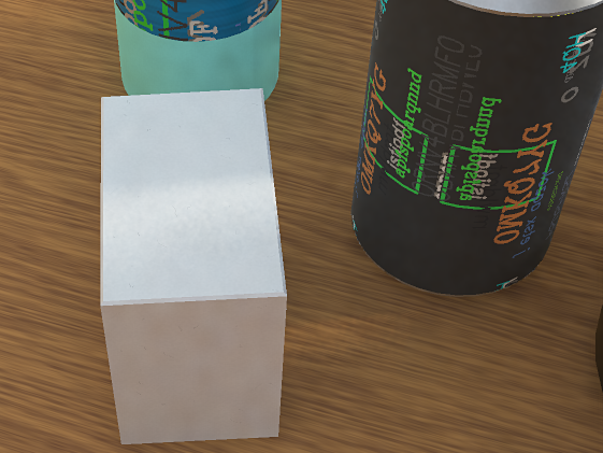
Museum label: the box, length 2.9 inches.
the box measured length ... 2.9 inches
